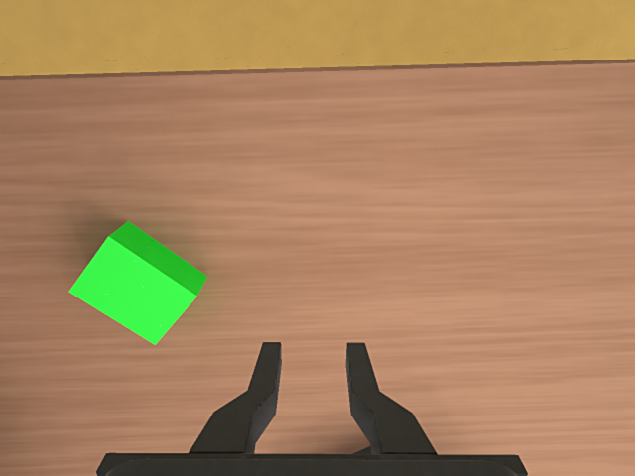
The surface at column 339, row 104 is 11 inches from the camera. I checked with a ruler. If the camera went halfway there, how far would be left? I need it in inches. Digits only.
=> 5.5
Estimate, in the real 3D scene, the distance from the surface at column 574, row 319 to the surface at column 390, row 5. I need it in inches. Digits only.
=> 46.8
